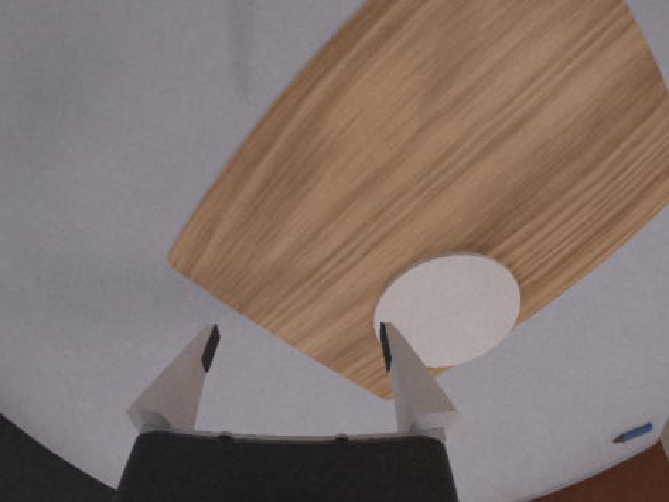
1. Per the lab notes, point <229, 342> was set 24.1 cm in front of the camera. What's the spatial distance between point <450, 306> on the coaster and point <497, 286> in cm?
About 3.2 cm.
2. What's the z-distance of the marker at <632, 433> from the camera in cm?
About 31.9 cm.
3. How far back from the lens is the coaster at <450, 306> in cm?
About 20.4 cm.
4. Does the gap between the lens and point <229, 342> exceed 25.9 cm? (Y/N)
N.
